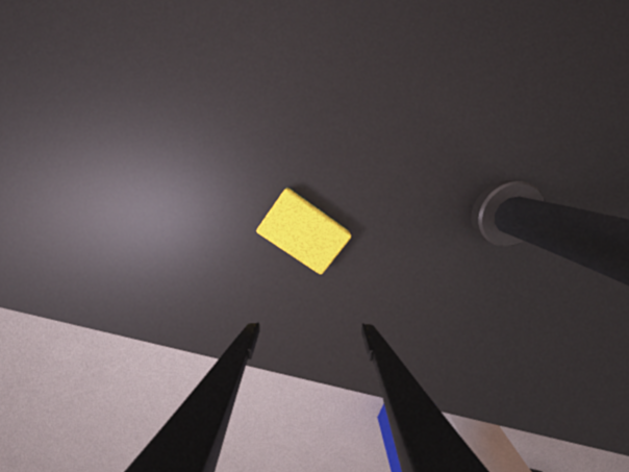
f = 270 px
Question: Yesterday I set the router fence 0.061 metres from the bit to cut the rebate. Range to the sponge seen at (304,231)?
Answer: Looks like 0.353 metres.

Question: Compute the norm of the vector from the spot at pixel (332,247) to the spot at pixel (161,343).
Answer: My estimate is 0.317 metres.

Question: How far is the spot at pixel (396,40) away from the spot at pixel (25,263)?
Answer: 0.587 metres

